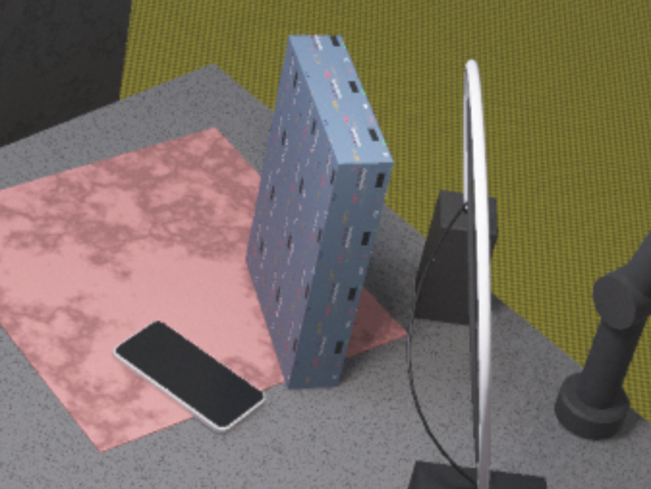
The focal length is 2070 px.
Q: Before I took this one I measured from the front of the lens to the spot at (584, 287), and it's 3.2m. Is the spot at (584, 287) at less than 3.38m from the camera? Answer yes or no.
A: yes
